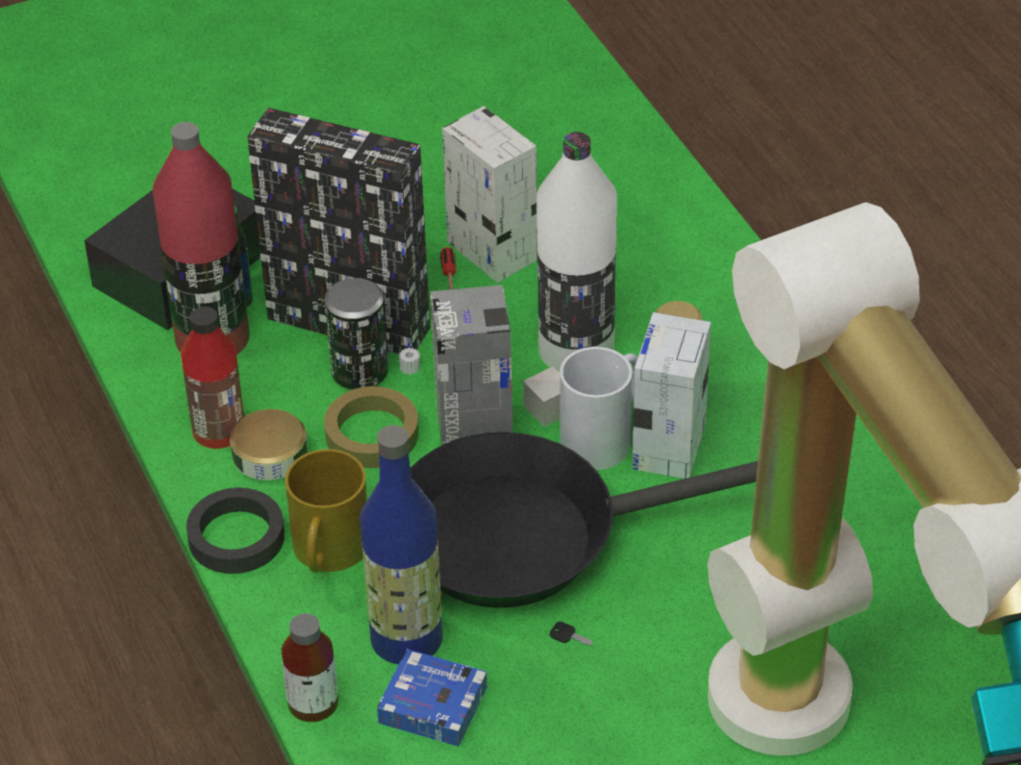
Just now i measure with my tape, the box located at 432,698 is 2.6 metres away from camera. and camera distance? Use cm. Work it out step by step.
Depth ~ 260.0 cm (your figure)
No estimate is needed, so the answer is 260.0 cm.
